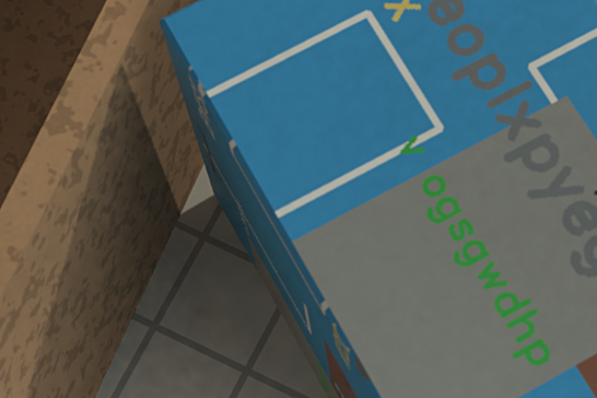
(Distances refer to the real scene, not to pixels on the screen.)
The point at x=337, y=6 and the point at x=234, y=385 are 95 millimetres apart.
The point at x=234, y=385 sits 303 millimetres from the camera.
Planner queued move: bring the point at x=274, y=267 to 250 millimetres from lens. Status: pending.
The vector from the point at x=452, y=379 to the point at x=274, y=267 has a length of 57 millimetres.
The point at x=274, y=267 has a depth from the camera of 266 millimetres.
